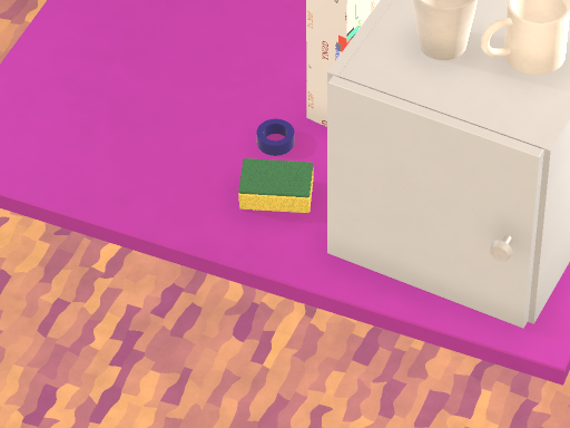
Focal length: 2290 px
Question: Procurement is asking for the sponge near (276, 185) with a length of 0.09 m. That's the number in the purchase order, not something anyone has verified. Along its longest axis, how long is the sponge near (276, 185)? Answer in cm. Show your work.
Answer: Distance from the camera ≈ 295.7 cm
Edge pixels: (240, 183), (312, 187)
Apparent span = √((312 - 240)² + (187 - 183)²) = 72 px
True span = distance from the camera · apparent span / focal length = 295.7 · 72 / 2290 = 9.3 cm
